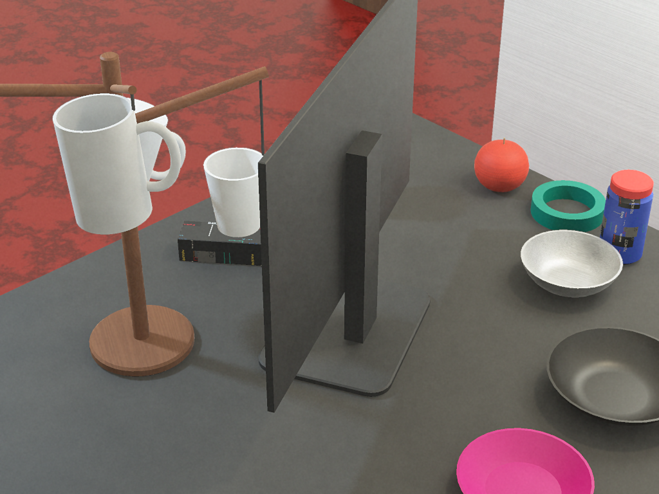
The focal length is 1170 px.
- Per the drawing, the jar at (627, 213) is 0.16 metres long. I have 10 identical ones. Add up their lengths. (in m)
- That would be 1.6 metres.
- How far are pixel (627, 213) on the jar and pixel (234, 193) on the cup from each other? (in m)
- Straight line: 0.76 metres.
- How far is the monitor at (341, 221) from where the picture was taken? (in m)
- The camera is 1.87 metres from the monitor at (341, 221).
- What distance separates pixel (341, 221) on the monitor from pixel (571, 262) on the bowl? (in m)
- It comes to 0.56 metres.
